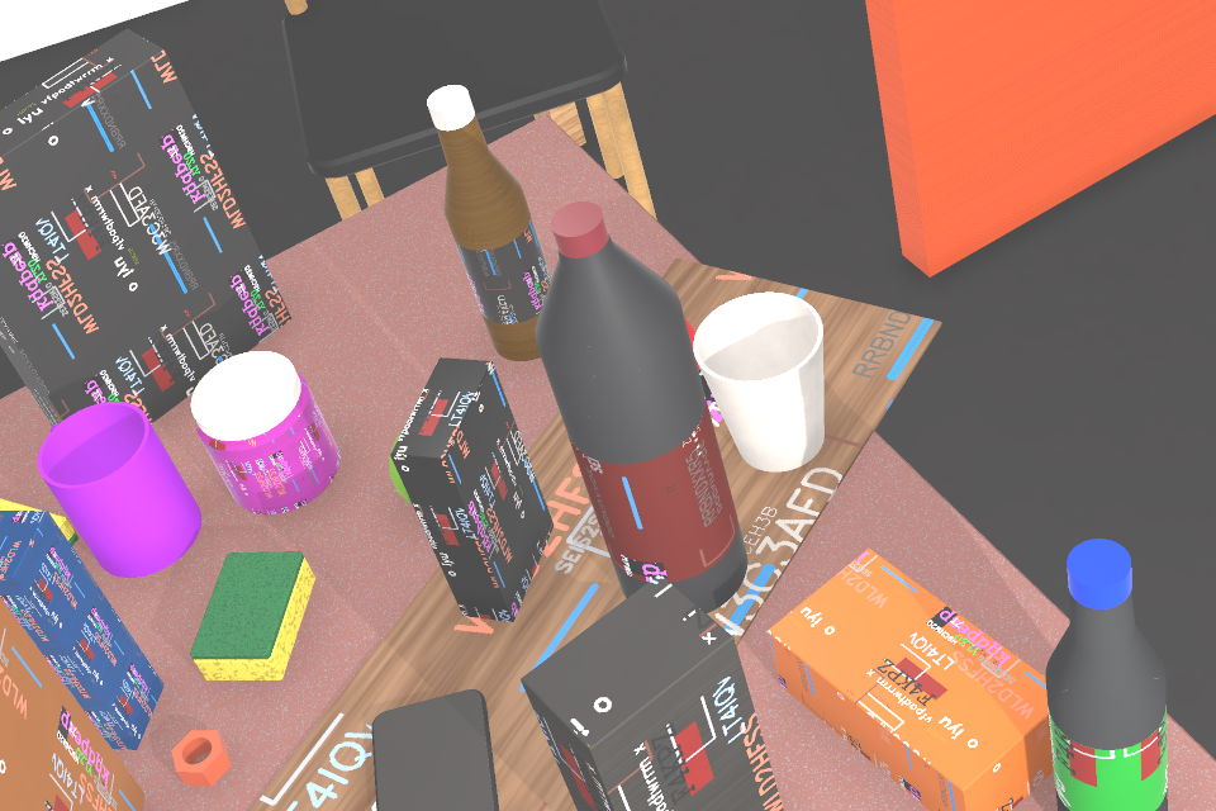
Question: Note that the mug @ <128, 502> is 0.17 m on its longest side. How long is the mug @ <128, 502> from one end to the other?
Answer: 0.17 m

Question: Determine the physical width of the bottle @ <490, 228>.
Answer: About 0.08 m

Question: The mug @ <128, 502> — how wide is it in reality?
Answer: About 0.11 m

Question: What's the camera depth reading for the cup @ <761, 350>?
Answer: About 1.68 m

